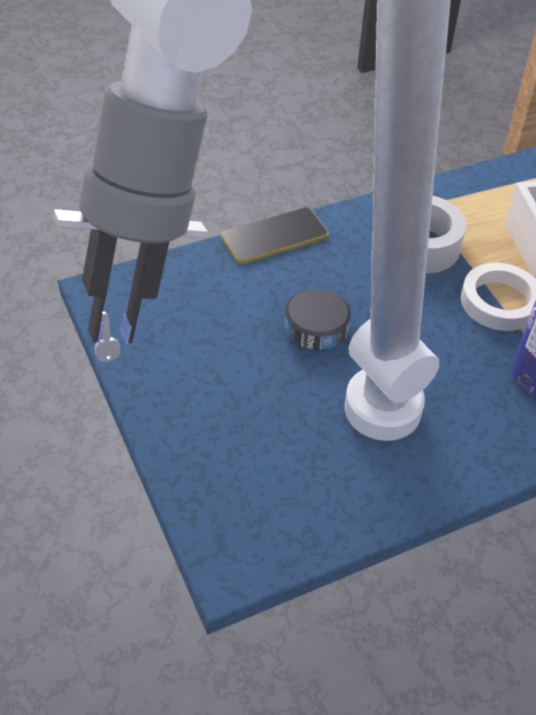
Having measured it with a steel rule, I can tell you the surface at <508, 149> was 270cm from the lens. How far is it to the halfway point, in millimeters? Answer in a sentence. It works out to 1350 millimeters.
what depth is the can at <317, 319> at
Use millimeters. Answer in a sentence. The depth at the can at <317, 319> is 1160 millimeters.
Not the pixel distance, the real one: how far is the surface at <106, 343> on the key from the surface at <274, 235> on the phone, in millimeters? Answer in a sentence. A string stretched from the surface at <106, 343> on the key to the surface at <274, 235> on the phone would measure 598 millimeters.
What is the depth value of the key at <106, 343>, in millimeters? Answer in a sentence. The key at <106, 343> is at a depth of 744 millimeters.
